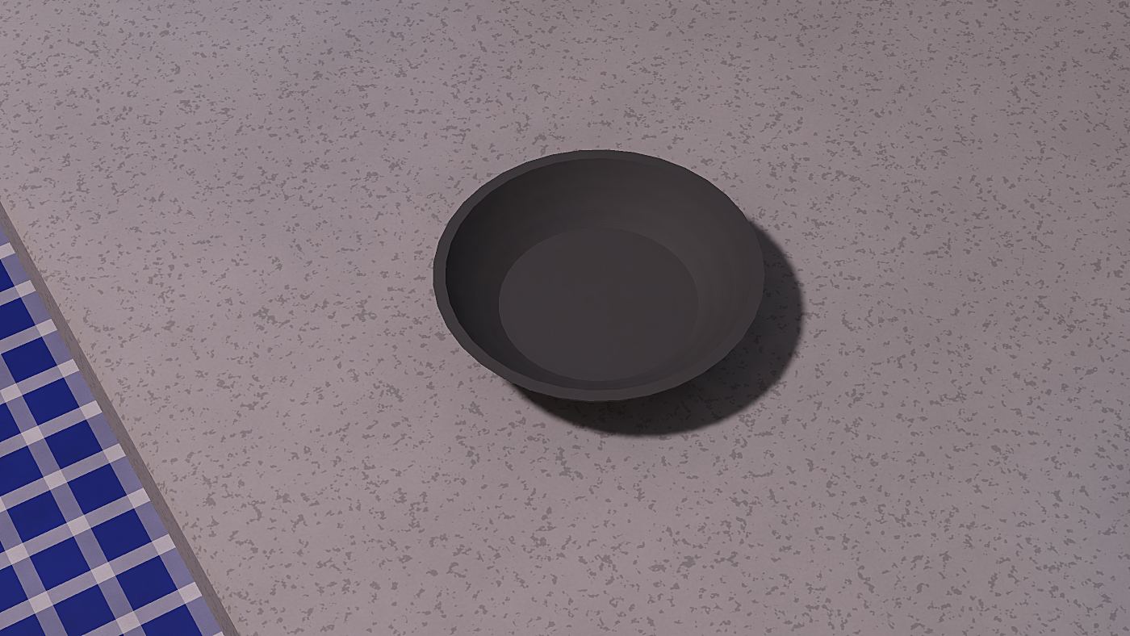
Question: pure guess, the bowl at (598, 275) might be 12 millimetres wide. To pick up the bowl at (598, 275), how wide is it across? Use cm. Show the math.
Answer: Depth: about 46.5 cm
Endpoints: (432, 281), (763, 270)
Size in pixels = sqrt((763 - 432)^2 + (281 - 270)^2) = 331 px
Focal length: about 1970 px
Physical size = depth * size in pixels / focal length = 46.5 * 331 / 1970 = 7.8 cm
